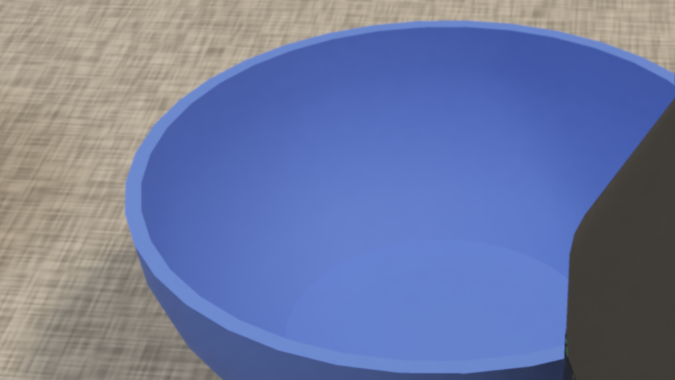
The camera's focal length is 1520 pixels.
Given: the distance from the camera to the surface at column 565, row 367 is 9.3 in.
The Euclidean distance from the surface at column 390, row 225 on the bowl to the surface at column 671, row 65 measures 5.3 in.
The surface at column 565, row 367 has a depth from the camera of 9.3 in.
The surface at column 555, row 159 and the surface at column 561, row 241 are 0.9 in apart.
